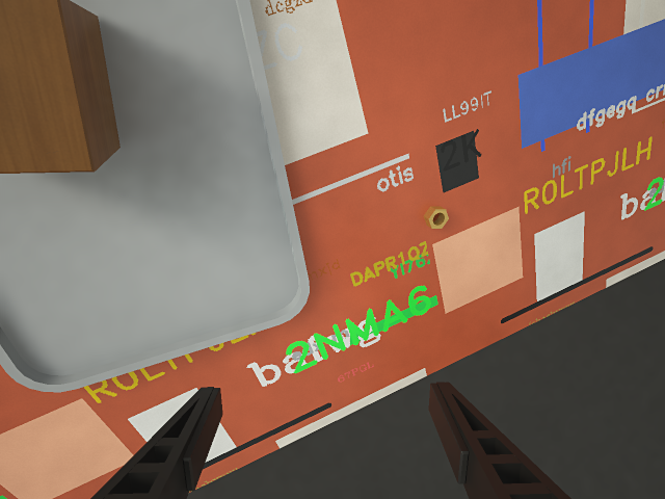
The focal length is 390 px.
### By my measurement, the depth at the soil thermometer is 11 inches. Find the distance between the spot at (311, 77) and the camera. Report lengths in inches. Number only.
8

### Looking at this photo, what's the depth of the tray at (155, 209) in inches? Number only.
8

